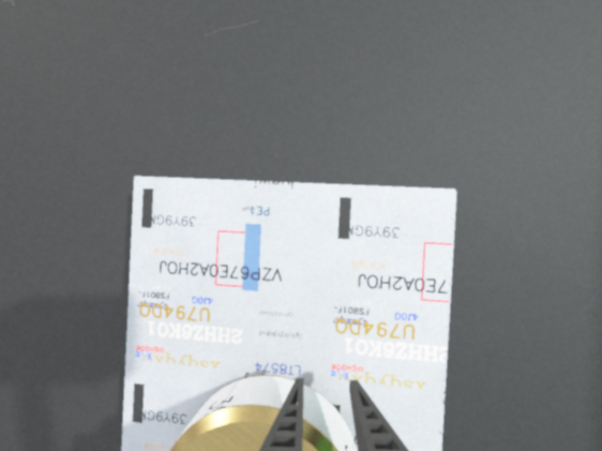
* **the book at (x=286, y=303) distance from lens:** 6.4 inches.
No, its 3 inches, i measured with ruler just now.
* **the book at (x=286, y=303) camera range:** 3 inches.
